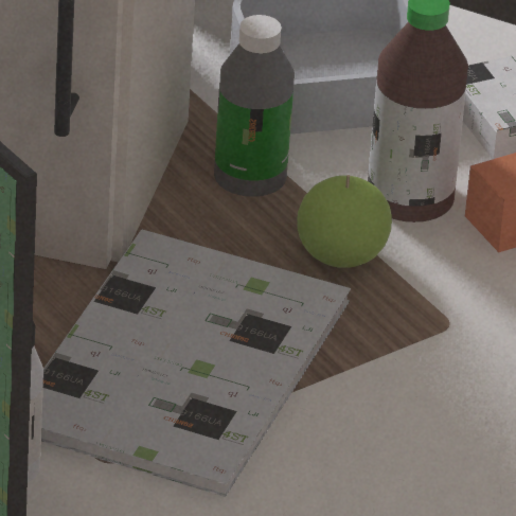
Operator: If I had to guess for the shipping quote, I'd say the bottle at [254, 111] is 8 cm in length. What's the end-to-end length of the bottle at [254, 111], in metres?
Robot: The true length of the bottle at [254, 111], not its pixel size, is 0.14m.
